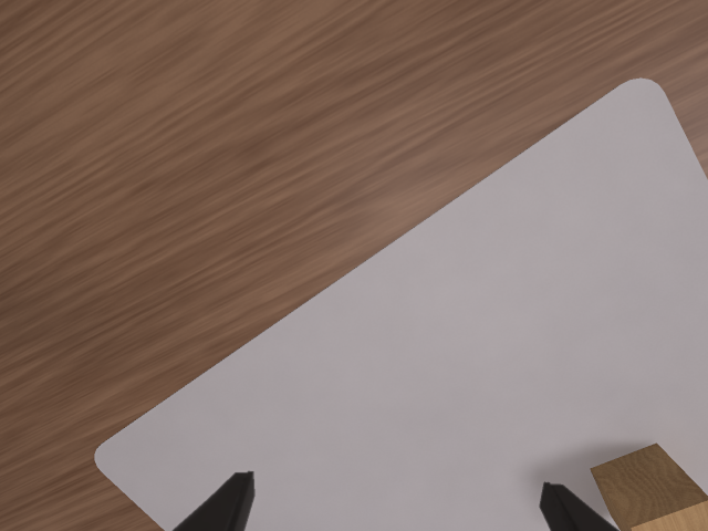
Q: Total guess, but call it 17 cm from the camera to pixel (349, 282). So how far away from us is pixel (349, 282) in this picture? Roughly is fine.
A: Close to 18 cm.
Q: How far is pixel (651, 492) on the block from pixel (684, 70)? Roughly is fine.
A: 17 cm
